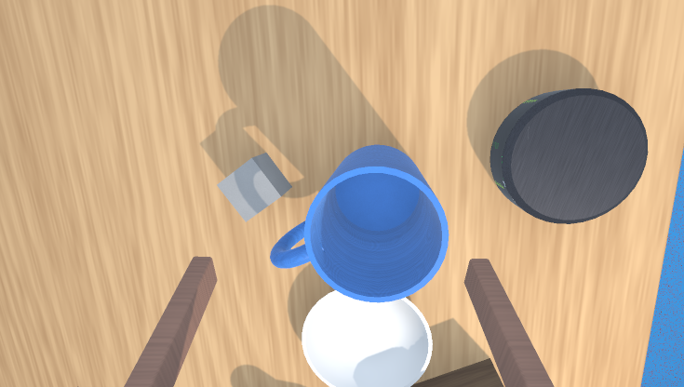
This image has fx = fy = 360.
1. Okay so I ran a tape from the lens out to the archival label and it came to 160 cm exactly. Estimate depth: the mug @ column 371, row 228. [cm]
Approximately 27.9 cm.
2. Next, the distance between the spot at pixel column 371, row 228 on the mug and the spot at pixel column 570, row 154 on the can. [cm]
Approximately 13.9 cm.
